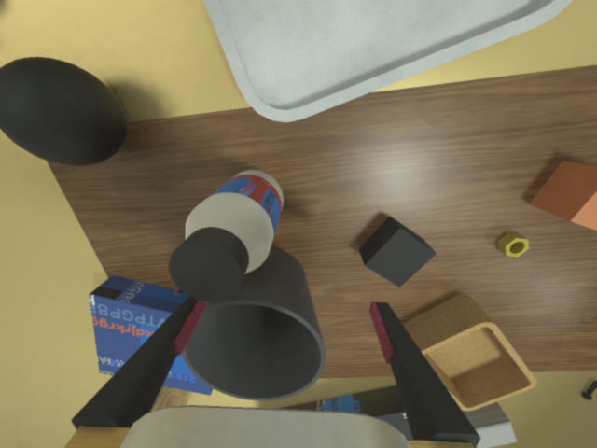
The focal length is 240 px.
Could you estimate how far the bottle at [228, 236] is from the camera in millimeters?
100
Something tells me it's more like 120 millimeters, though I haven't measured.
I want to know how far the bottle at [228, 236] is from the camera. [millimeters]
100
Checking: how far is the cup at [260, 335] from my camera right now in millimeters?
199
